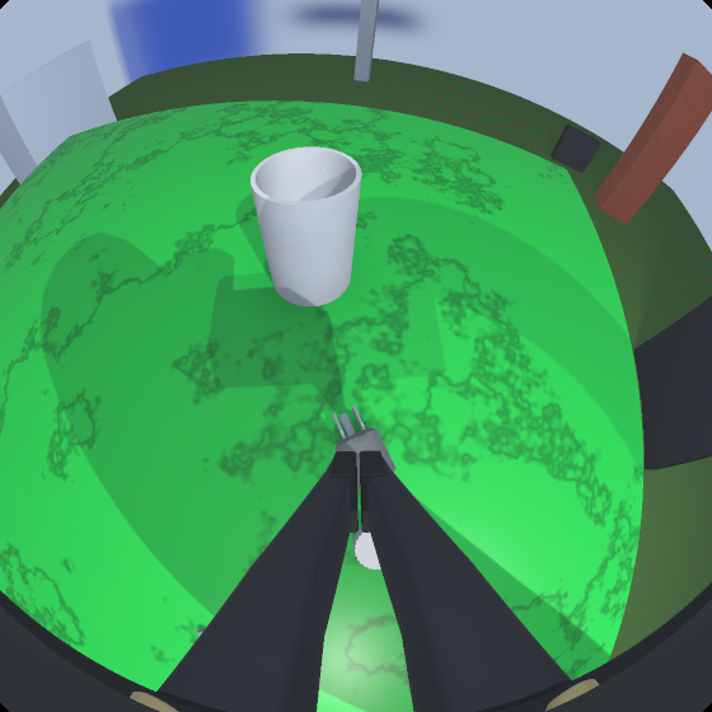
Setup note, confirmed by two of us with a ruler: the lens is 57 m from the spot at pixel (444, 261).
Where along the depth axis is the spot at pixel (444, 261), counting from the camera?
It looks closer to 0.266 m, so I'd double-check that 57 m.

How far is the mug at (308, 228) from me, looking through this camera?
~0.16 m

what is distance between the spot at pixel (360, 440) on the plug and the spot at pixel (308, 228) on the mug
~0.121 m

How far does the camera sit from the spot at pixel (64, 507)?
~0.149 m

